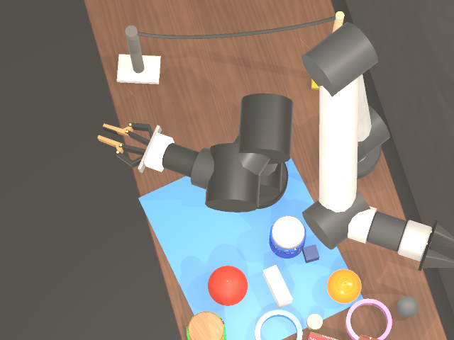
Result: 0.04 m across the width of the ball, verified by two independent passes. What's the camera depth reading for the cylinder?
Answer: 2.58 m
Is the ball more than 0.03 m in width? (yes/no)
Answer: yes
